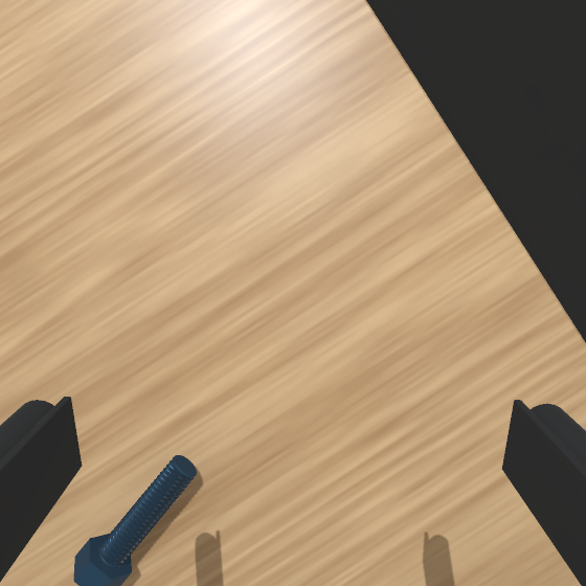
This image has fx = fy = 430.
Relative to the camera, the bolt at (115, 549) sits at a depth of 22.1 cm.
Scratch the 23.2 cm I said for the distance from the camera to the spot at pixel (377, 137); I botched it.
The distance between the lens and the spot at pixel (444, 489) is 24.1 cm.
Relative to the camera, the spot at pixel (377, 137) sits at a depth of 23.8 cm.
